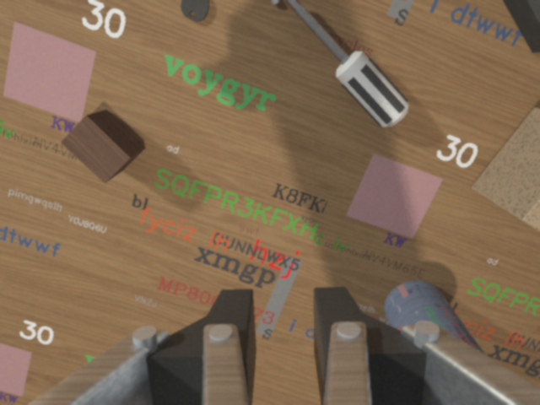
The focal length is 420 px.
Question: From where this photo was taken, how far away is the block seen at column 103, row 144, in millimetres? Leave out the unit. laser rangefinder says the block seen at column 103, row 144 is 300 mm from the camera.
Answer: 300

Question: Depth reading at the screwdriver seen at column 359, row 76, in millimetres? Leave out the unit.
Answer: 294

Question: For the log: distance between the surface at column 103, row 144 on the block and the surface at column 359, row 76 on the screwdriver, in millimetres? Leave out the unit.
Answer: 188

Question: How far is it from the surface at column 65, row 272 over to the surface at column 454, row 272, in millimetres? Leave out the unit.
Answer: 345

